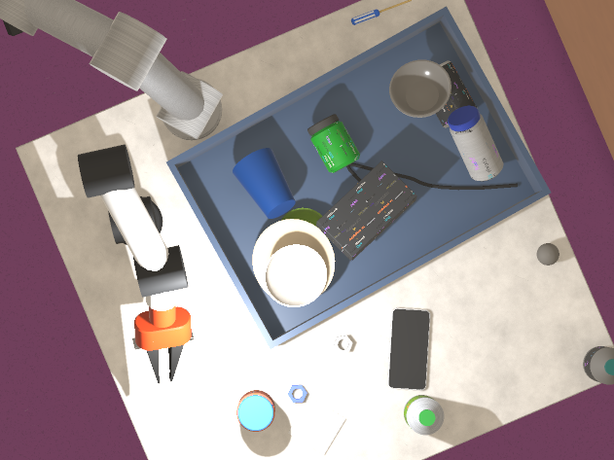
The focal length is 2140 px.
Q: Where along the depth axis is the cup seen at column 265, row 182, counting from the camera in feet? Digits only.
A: 13.2
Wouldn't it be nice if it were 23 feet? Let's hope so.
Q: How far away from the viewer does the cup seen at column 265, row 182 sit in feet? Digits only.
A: 13.2
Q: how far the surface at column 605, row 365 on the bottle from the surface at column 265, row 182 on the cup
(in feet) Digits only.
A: 2.4
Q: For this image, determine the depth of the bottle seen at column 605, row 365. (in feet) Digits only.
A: 13
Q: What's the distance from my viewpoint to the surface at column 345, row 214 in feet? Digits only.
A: 13.1
